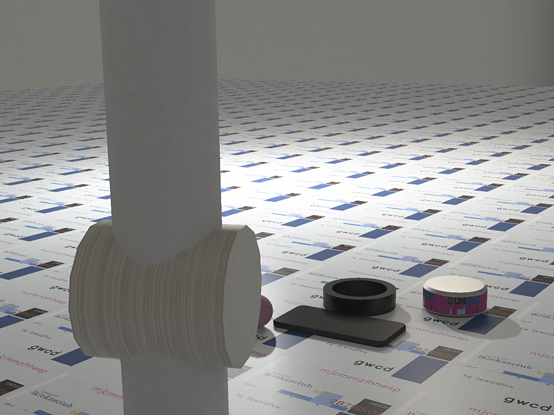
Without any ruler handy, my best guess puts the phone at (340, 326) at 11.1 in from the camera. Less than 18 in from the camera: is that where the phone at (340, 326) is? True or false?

false

